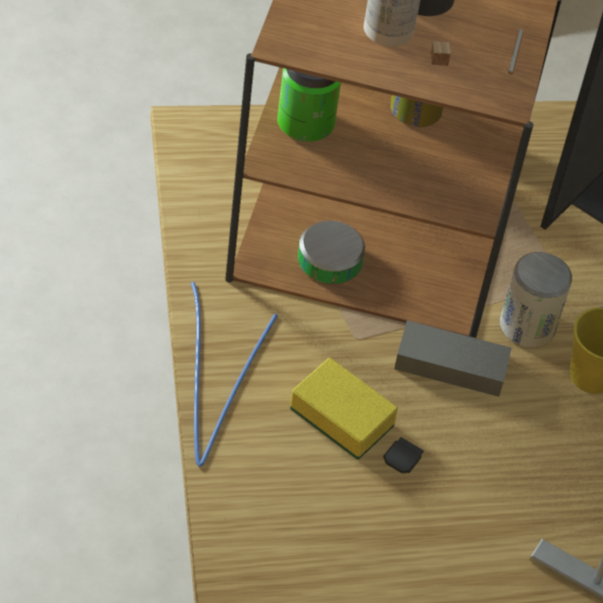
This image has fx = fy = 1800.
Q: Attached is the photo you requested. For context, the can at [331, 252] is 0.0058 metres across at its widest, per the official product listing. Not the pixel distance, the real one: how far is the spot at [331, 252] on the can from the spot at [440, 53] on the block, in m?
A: approx. 0.38 metres
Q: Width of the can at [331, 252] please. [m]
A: That 0.0058 metres doesn't fit this picture. I'd estimate 0.08 metres.
